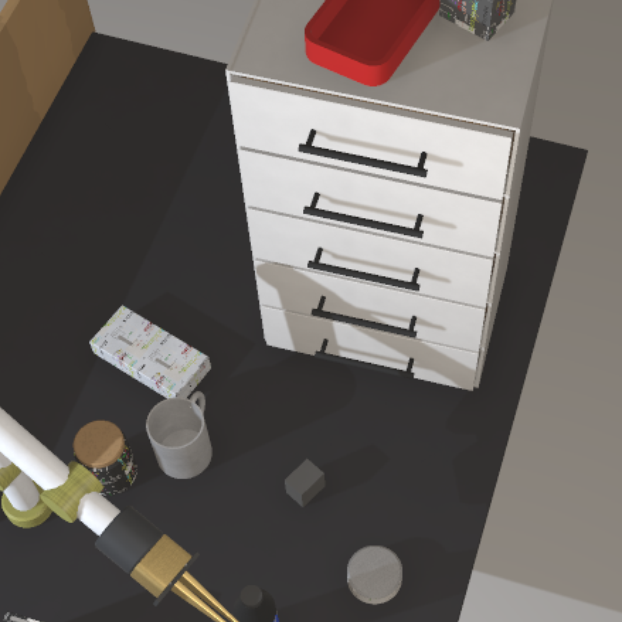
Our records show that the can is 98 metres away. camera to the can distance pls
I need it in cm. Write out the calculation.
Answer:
98 metres can't be right, so I'll go by the picture.
True size ≈ 8.2 cm
Edges: (347, 574), (401, 574)
Size in pixels = 401 - 347 = 54 px
Focal length ≈ 1250 px
Distance = focal length * true size / size in pixels = 1250 * 8.2 / 54 = 189.8 cm
